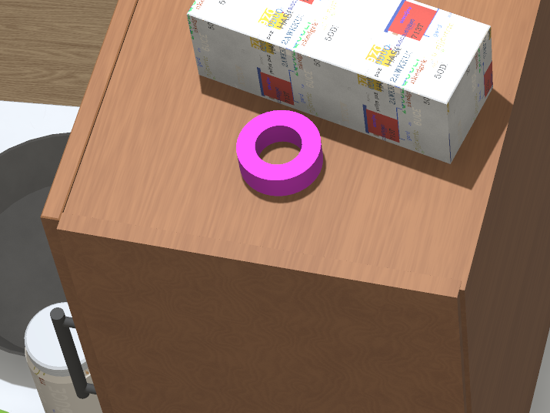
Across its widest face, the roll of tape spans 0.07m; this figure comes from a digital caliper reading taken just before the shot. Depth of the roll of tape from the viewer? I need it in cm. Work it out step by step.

Actual size = 7.0 cm, as given
Edges: (239, 161), (321, 144)
Apparent size = sqrt((321 - 239)^2 + (161 - 144)^2) = 84 px
Focal length: about 2510 px
Distance from the camera = focal length * actual size / apparent size = 2510 * 7.0 / 84 = 209.2 cm
